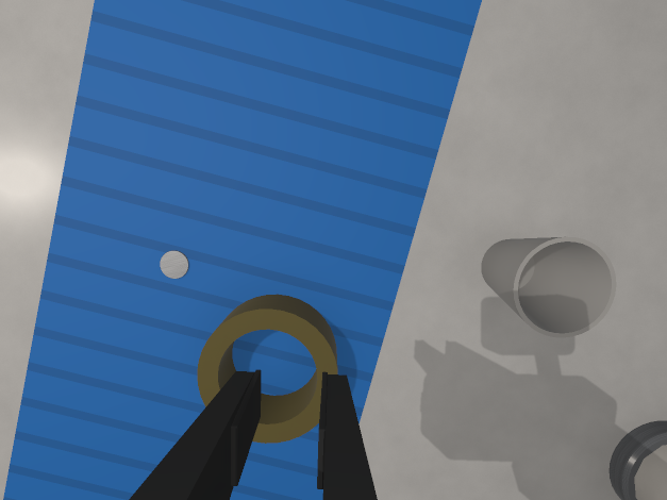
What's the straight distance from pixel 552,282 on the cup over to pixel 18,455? 49 cm
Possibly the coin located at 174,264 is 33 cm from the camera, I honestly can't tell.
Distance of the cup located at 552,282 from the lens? 33 cm
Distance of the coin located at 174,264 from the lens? 36 cm
